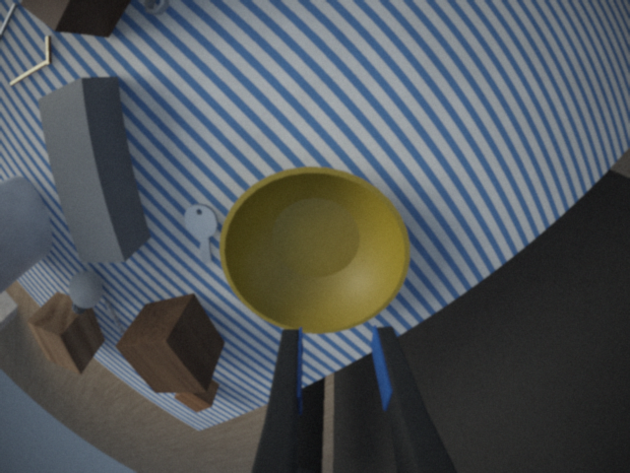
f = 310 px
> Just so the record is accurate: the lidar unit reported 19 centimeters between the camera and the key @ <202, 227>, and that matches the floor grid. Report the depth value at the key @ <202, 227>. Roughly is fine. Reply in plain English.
19 centimeters from the camera.
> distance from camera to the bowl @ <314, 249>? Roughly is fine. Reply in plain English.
19 centimeters.
